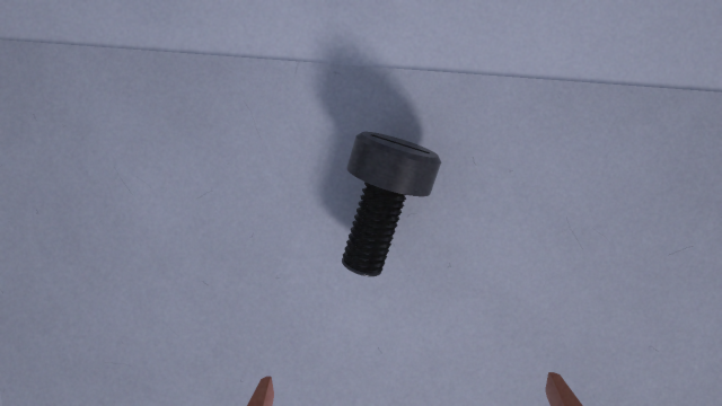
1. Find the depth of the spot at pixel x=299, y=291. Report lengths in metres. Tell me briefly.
Somewhere near 0.244 m.
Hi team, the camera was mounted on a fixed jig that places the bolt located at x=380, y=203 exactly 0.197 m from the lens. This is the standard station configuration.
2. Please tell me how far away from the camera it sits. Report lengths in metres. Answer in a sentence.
The depth is 0.197 m.
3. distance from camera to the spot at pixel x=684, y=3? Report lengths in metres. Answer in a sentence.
The camera is 0.186 m from the spot at pixel x=684, y=3.
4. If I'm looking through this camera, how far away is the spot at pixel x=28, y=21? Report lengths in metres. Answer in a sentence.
It's 0.234 m away.
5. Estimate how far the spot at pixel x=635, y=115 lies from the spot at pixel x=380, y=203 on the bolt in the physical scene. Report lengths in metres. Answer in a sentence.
It comes to 0.114 m.
